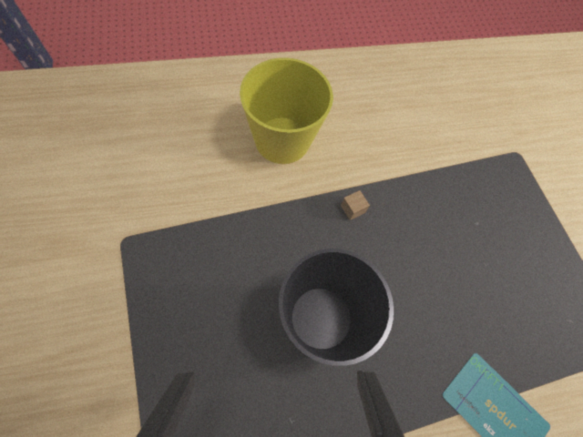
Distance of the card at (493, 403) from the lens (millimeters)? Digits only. 339
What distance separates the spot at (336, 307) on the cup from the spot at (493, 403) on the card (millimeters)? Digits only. 164
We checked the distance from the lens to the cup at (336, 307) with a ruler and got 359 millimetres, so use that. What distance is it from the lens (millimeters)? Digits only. 359
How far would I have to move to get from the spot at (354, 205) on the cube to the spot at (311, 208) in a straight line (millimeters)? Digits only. 47
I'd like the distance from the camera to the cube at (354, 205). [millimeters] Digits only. 385
